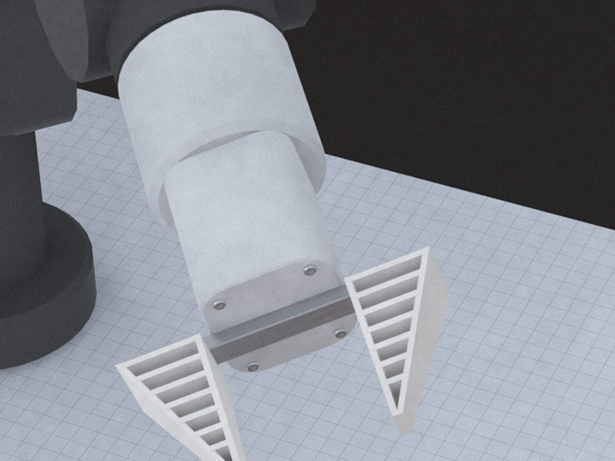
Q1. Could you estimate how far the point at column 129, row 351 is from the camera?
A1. ~1.38 m

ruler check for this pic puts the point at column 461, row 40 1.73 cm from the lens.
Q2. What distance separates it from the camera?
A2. About 1.73 m, going by the photo. Is 1.73 cm a typo?

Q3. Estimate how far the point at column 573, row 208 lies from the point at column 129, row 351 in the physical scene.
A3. ~0.49 m

